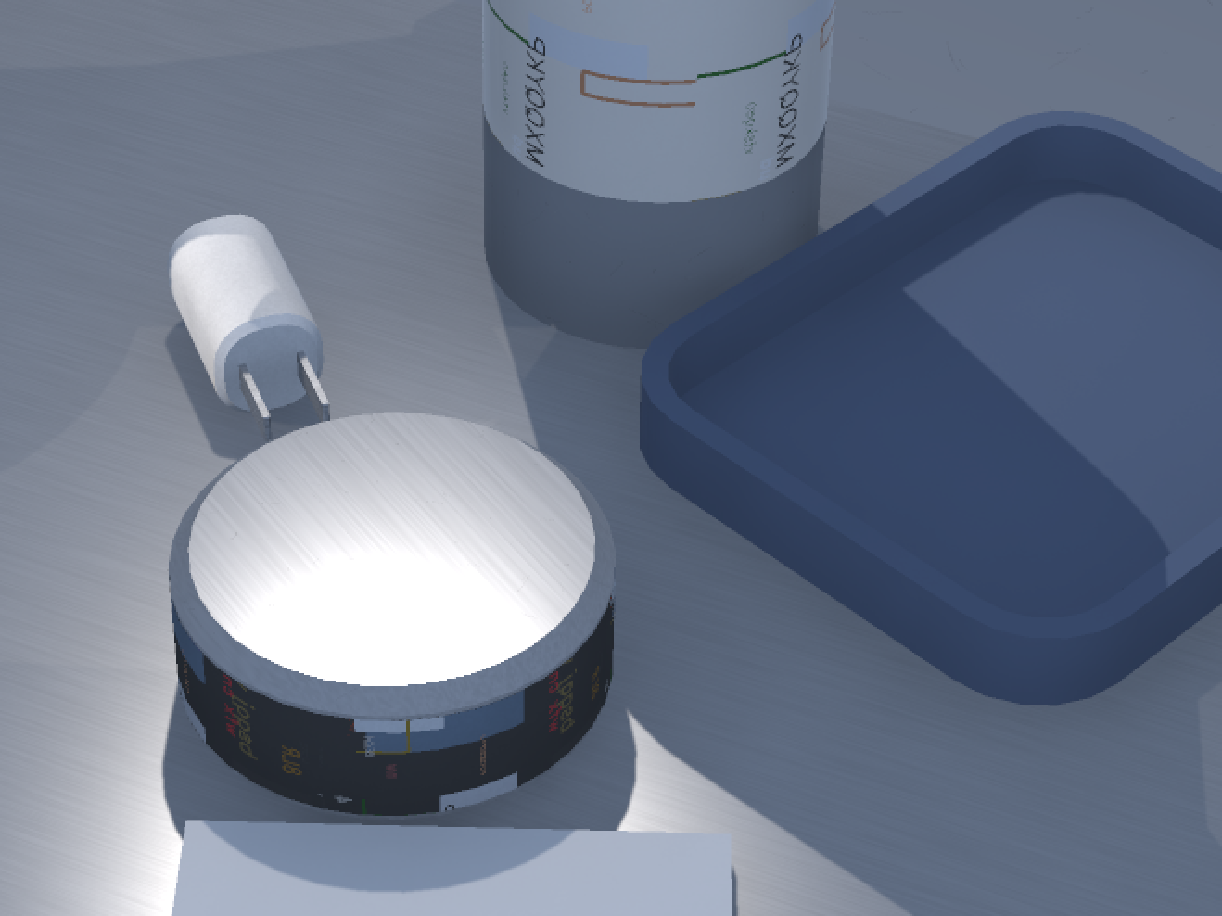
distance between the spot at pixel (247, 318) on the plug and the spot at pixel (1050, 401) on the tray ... 7 in
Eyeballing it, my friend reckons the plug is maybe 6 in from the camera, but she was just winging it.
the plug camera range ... 27 in
